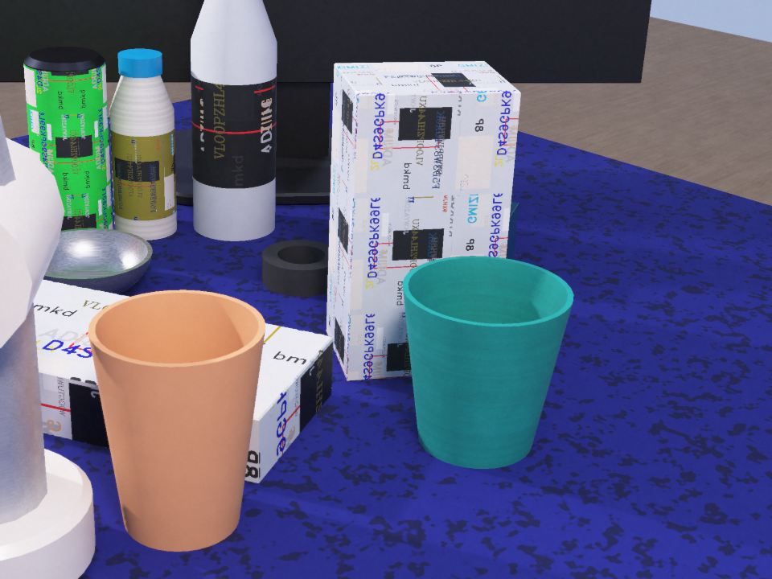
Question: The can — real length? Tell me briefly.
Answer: Around 4.8 inches long.

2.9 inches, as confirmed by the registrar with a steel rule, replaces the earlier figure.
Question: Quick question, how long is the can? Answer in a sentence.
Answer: It's 2.9 inches.

